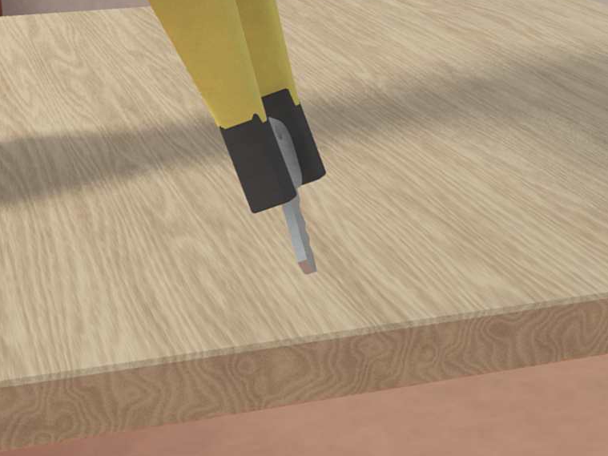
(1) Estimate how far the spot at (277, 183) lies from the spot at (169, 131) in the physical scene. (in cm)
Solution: 53.5 cm
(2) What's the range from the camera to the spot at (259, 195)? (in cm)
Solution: 35.4 cm
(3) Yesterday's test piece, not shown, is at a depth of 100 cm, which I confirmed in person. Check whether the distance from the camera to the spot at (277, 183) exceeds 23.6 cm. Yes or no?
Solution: yes
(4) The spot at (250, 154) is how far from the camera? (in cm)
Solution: 35.3 cm
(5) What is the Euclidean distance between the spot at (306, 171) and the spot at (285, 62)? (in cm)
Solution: 2.9 cm
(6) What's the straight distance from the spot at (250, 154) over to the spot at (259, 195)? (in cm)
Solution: 1 cm
